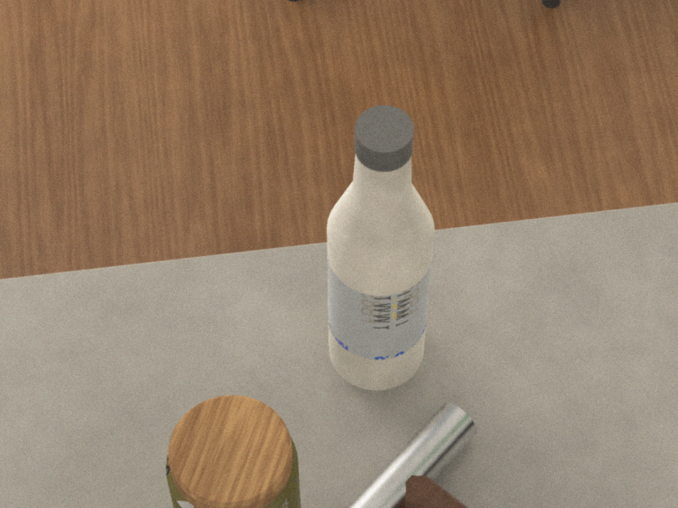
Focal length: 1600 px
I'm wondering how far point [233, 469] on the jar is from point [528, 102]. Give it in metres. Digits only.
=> 1.526
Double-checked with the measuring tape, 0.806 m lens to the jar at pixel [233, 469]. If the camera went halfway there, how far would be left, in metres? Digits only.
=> 0.403
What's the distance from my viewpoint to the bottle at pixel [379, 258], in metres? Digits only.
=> 0.87
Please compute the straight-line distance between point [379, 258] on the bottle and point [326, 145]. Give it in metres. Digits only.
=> 1.362
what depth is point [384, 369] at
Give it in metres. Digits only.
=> 0.97
